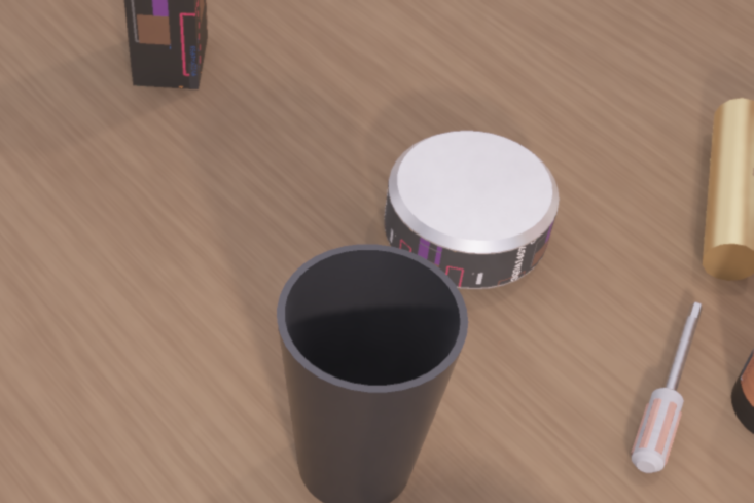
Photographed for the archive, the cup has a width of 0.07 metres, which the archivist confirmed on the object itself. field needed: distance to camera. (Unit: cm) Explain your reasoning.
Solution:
Actual size: about 7.0 cm, as given
Endpoints: (280, 342), (437, 406)
Size in pixels = sqrt((437 - 280)^2 + (406 - 342)^2) = 170 px
Focal length: about 1210 px
Distance from the camera = focal length * actual size / size in pixels = 1210 * 7.0 / 170 = 49.8 cm
